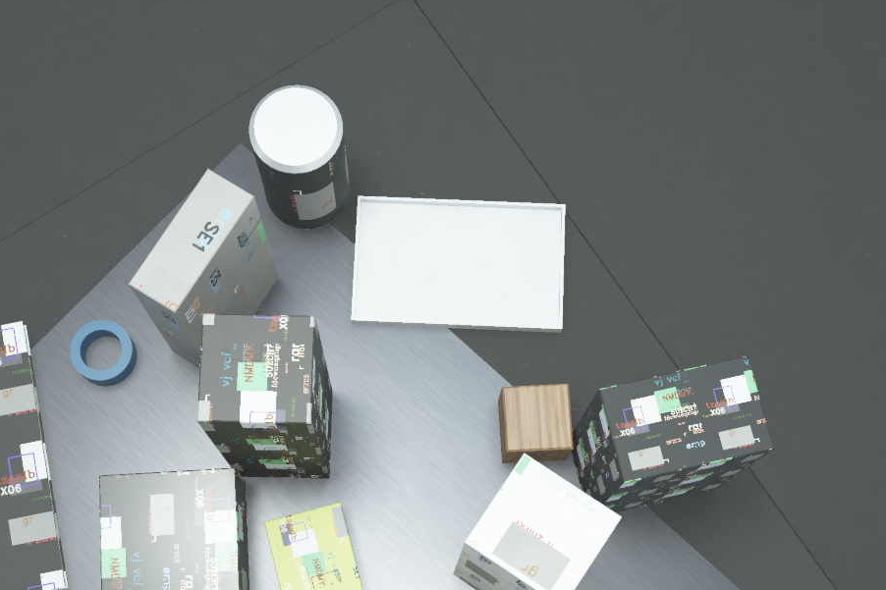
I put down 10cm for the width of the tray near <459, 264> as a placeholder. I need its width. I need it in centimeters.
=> 10.2
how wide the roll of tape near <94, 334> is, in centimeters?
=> 4.6
